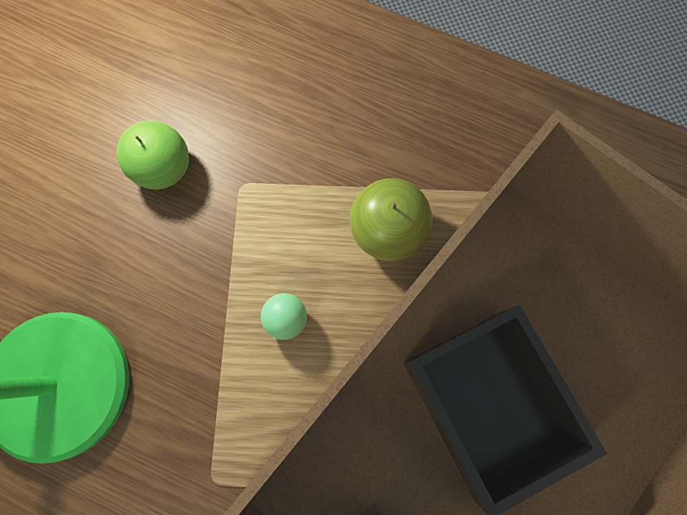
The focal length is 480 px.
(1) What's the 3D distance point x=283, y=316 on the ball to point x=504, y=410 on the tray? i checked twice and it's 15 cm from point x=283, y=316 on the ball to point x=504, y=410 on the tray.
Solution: It's 15 cm.
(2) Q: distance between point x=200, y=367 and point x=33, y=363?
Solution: It comes to 10.3 cm.
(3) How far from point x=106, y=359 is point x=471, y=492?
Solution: I get 23.9 cm.
